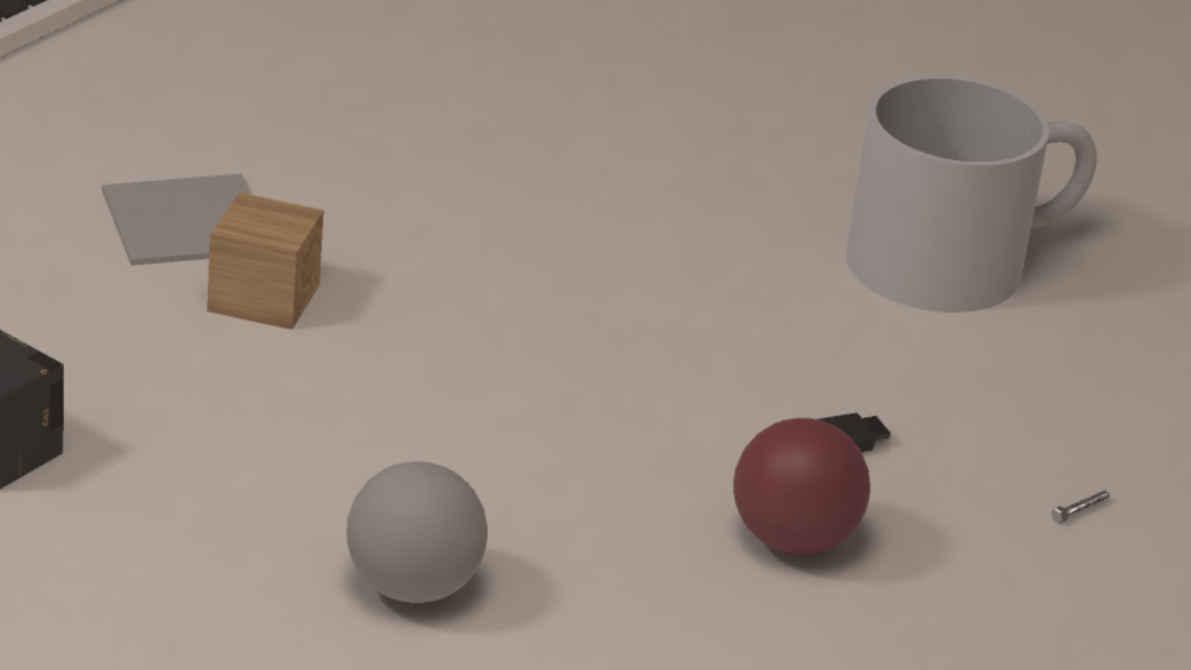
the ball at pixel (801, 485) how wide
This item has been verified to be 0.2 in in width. Roughly 0.2 ft. The 0.2 in figure must have the wrong number or unit.
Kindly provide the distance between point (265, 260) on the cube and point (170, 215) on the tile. around 0.3 ft
